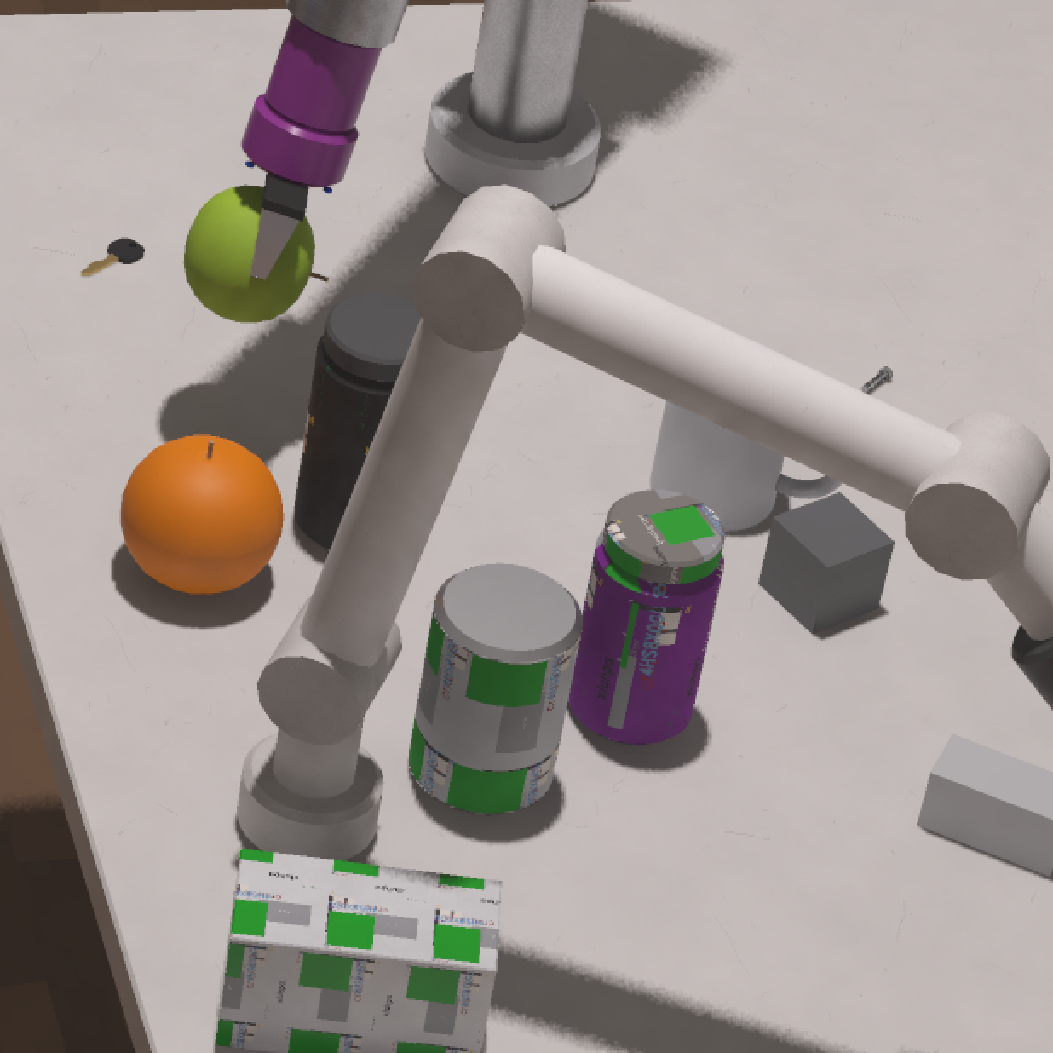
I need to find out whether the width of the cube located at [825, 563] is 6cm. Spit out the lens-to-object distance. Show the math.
Real size ≈ 7.4 cm
Endpoints: (777, 516), (875, 608)
Apparent size = sqrt((875 - 777)^2 + (608 - 516)^2) = 134 px
Focal length ≈ 5110 px
Distance = focal length * real size / apparent size = 5110 * 7.4 / 134 = 282.2 cm
